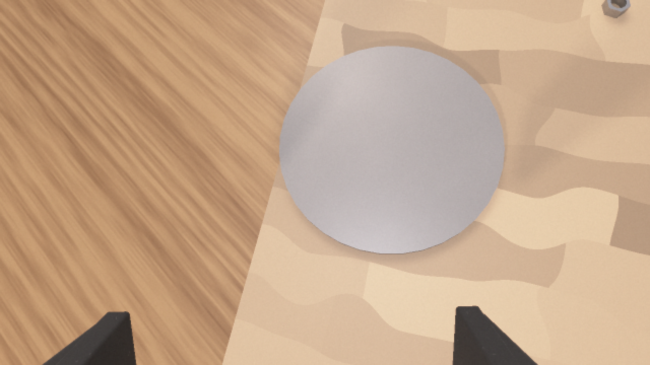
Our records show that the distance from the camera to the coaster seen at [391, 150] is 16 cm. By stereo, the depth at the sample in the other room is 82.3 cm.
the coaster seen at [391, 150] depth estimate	16 cm
